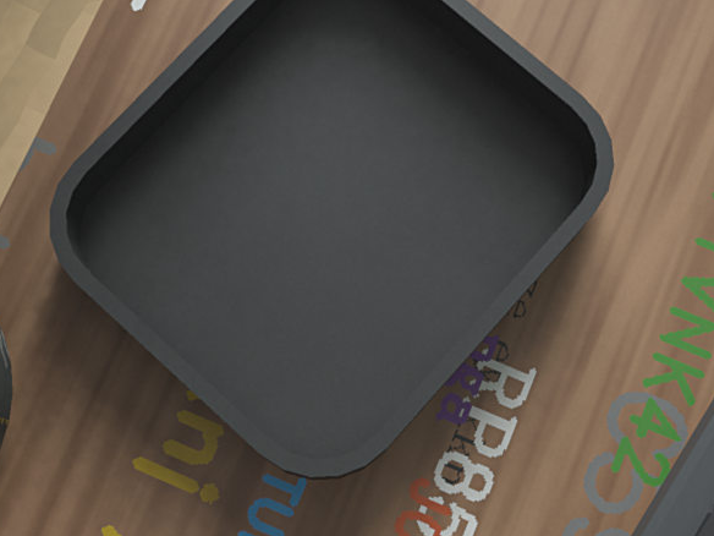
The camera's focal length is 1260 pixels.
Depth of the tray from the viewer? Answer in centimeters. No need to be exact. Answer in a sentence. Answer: The depth is 31 cm.
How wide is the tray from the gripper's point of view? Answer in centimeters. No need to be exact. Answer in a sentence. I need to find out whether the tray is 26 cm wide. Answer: I'd say 11 cm.
